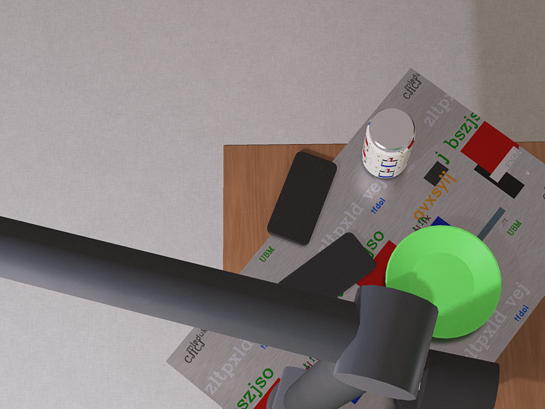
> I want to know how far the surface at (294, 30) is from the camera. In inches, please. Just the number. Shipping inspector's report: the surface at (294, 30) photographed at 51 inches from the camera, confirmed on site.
51
